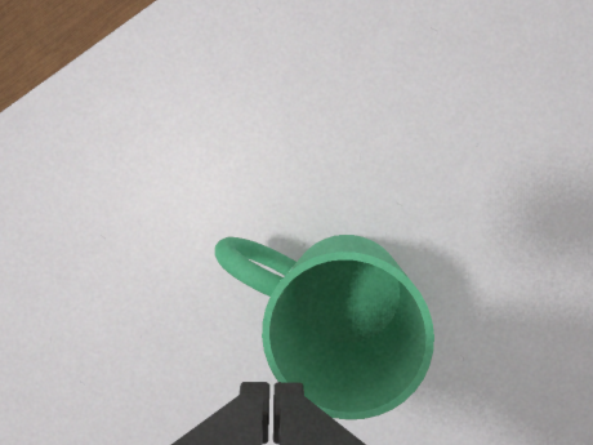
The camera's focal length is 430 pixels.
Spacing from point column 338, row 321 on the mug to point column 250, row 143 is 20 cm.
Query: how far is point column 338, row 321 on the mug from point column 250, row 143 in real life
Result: 20 cm.
